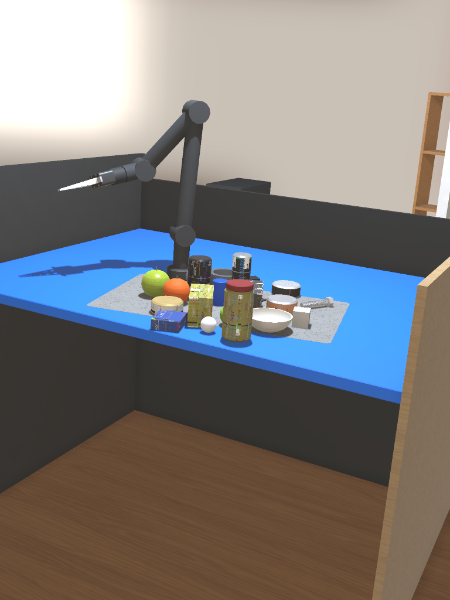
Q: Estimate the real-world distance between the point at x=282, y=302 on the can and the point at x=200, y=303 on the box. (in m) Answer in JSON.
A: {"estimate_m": 0.27}
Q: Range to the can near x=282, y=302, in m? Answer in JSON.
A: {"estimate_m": 1.95}
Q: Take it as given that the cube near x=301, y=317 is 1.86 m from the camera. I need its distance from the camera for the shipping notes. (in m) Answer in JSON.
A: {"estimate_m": 1.86}
